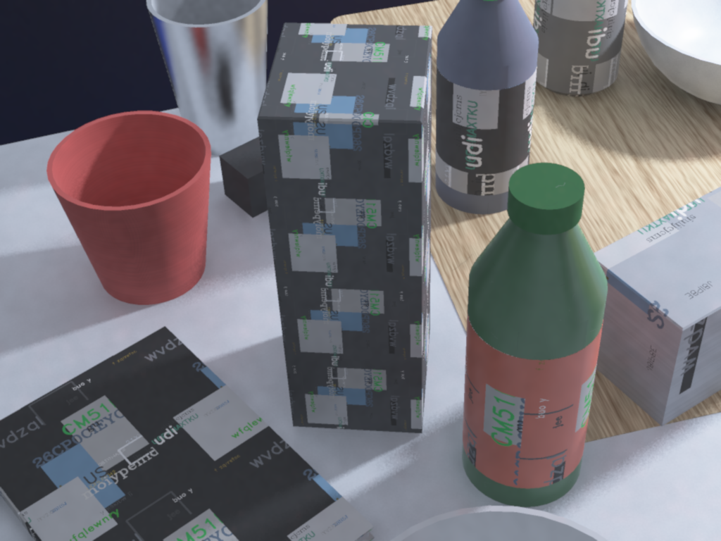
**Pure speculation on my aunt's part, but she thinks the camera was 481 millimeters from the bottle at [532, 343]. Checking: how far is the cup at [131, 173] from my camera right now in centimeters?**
68.3 centimetres

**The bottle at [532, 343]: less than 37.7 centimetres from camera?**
no

